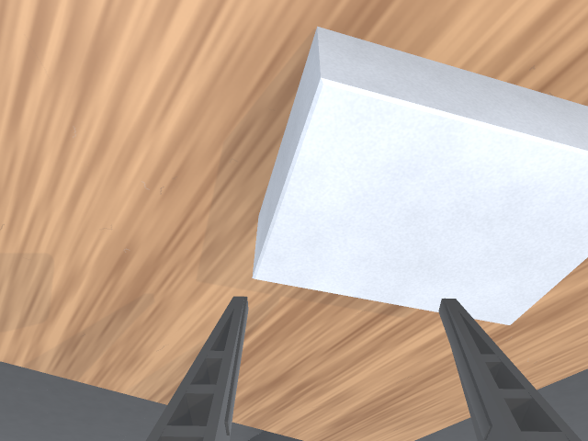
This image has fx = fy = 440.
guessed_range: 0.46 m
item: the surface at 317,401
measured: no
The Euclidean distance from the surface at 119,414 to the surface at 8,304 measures 2.05 m.
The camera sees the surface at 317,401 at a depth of 0.254 m.
